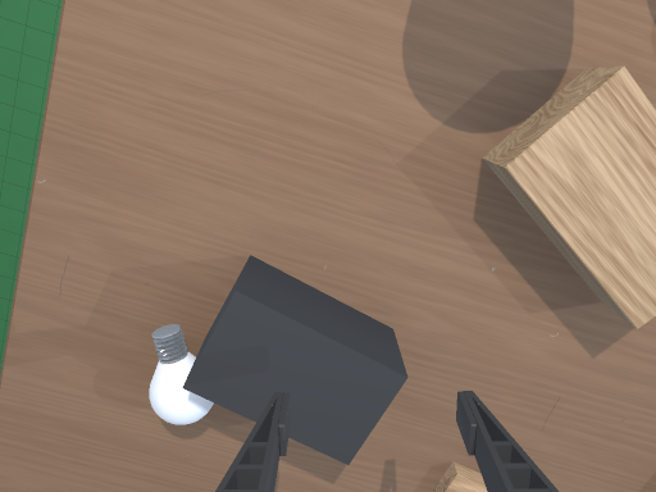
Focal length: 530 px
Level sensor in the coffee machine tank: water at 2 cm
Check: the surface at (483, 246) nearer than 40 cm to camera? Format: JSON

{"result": true}

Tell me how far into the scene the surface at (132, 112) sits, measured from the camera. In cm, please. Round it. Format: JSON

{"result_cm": 24}

